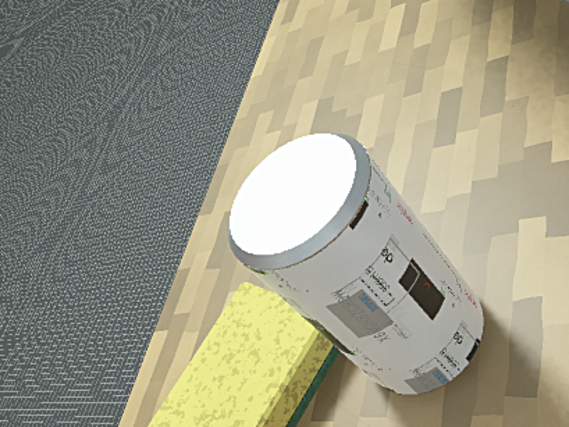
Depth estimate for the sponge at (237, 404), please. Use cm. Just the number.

35.7

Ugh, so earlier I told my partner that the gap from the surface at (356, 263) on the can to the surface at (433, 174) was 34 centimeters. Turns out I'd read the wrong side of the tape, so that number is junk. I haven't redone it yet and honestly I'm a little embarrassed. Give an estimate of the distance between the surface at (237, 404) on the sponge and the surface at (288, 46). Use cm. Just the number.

34.1

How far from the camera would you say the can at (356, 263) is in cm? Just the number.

25.9

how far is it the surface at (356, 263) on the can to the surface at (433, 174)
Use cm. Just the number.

16.8

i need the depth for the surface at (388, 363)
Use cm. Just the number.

30.3

